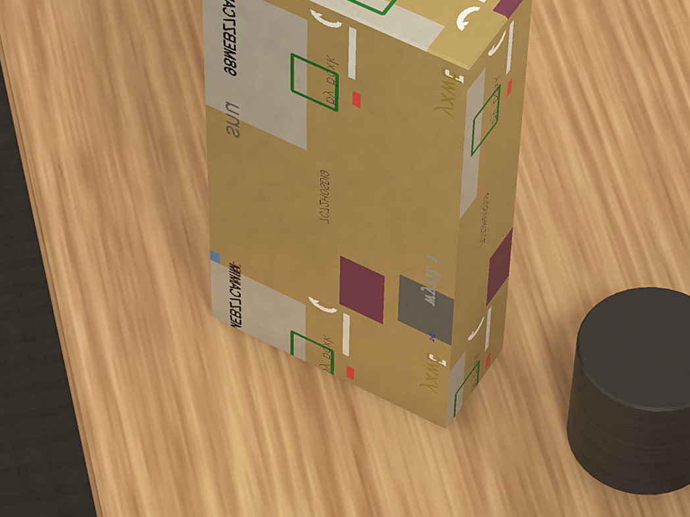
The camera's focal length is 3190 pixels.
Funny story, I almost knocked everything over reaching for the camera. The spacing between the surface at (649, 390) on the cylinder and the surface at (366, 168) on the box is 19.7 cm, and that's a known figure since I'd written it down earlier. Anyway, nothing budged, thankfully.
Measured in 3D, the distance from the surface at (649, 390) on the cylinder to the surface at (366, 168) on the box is 19.7 cm.
